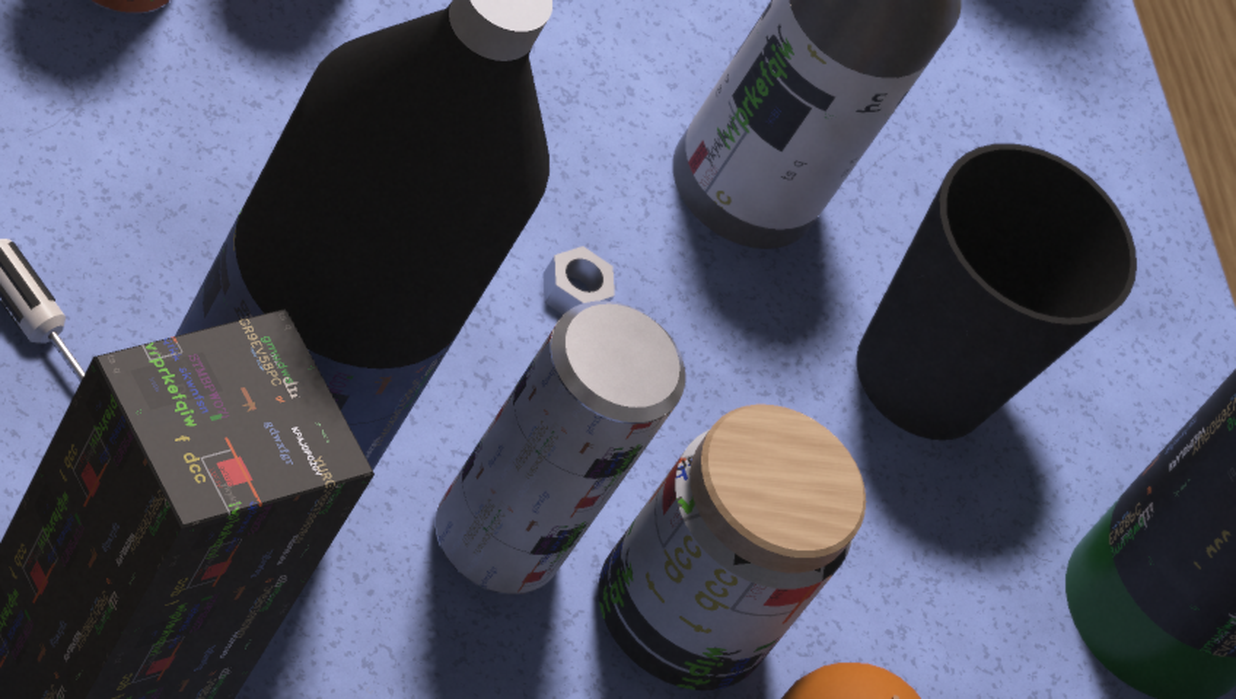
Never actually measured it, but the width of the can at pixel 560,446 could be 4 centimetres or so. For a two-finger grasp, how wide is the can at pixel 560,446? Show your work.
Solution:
Distance from the camera ≈ 148.8 cm
Edges: (500, 409), (617, 487)
Span in the image = √((617 − 500)² + (487 − 409)²) = 141 px
Focal length ≈ 4000 px
Actual span = distance from the camera × span in the image ÷ focal length = 148.8 × 141 ÷ 4000 = 5.2 cm
